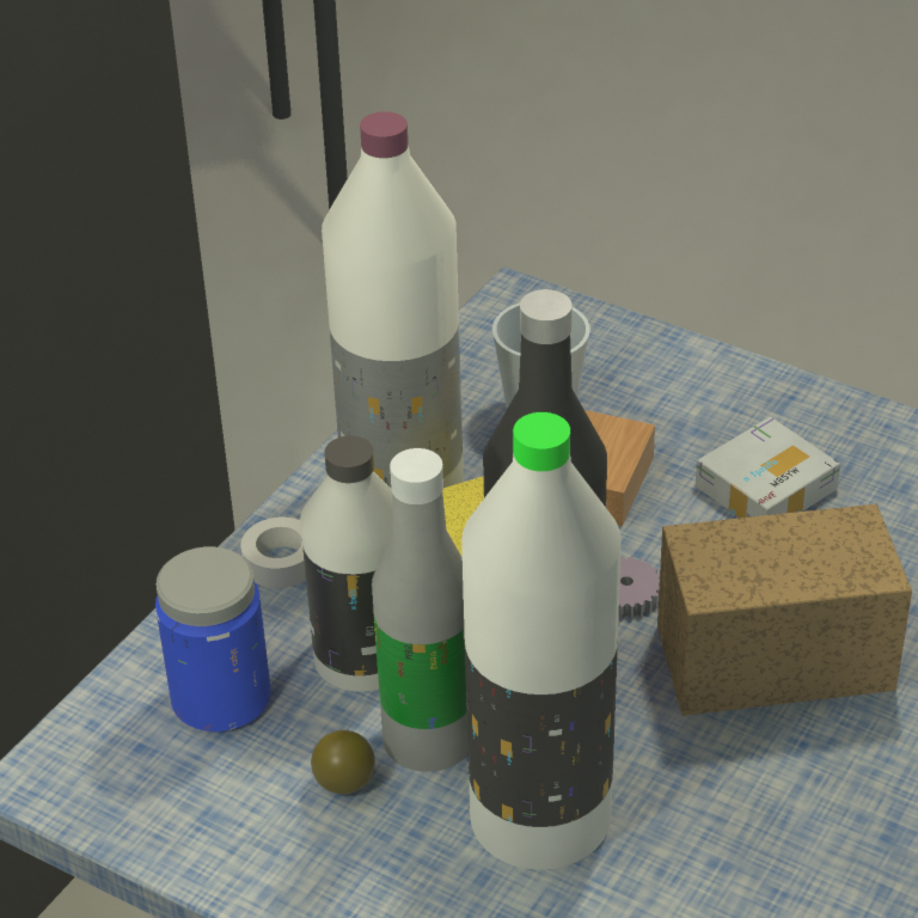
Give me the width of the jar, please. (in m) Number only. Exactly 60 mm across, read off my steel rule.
0.06
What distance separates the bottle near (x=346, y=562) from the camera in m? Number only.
1.28
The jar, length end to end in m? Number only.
0.12
